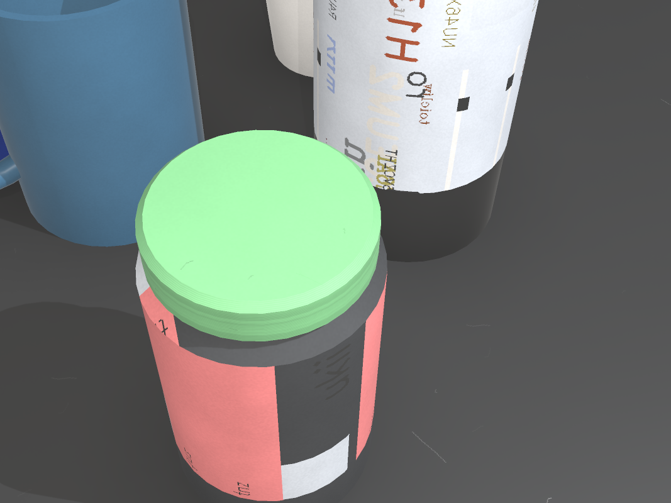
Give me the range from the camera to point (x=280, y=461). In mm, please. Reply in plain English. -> In camera coordinates, point (x=280, y=461) has a depth of 253 millimetres.
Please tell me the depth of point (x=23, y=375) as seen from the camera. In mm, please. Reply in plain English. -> Point (x=23, y=375) sits 328 millimetres from the camera.
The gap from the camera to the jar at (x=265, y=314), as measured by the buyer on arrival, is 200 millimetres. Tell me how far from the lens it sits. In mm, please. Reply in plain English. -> The z-distance from the camera to the jar at (x=265, y=314) is 200 millimetres.
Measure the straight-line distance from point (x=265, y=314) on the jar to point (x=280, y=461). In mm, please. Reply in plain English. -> The 3D distance between point (x=265, y=314) on the jar and point (x=280, y=461) comes to 66 millimetres.
